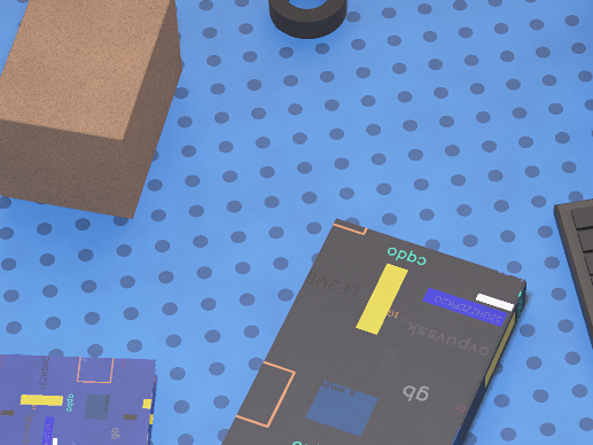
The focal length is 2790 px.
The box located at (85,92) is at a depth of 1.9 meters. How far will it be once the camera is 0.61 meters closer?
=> That comes to 1.29 meters.
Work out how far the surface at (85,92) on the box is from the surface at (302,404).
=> Straight line: 0.26 meters.
